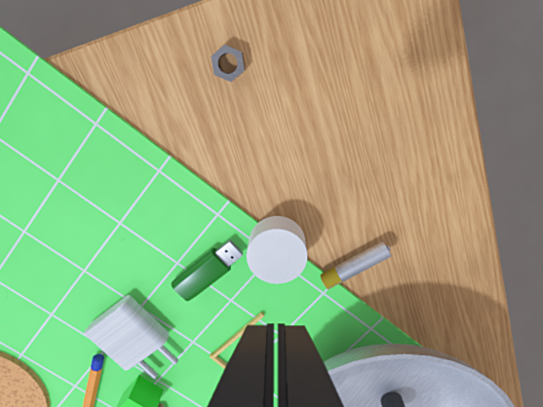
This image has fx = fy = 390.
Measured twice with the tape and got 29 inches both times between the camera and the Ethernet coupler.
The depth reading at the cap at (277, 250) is 9 inches.
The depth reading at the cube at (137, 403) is 10 inches.
